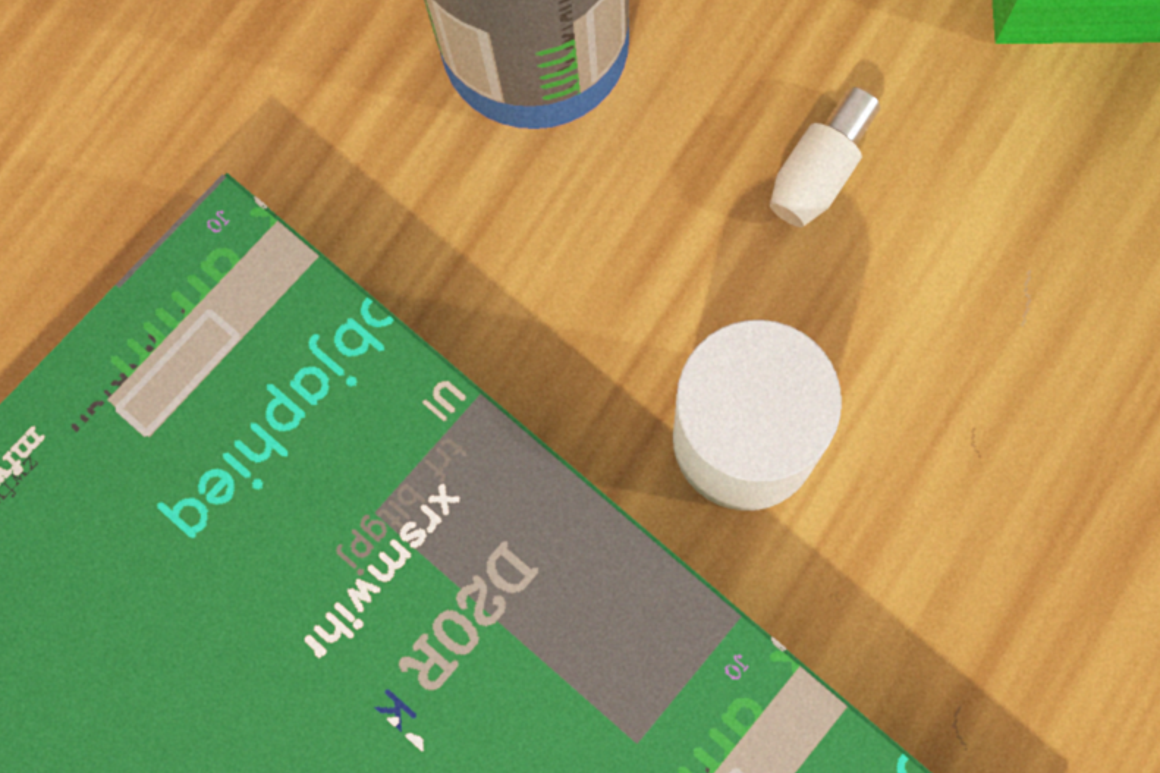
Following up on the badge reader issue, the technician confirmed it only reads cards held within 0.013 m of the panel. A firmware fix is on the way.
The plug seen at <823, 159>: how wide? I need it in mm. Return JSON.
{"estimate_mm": 14}
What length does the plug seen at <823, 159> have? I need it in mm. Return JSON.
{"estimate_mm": 36}
